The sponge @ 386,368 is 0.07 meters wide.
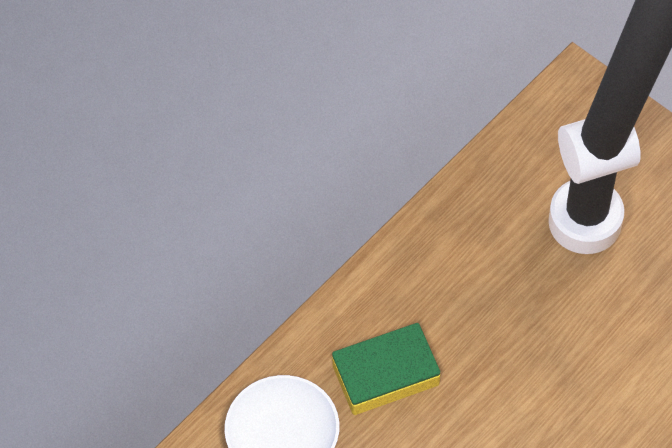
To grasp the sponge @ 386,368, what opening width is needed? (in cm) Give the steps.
Real size ≈ 7.0 cm (as stated)
There's nothing to calculate: the width is 7.0 cm.
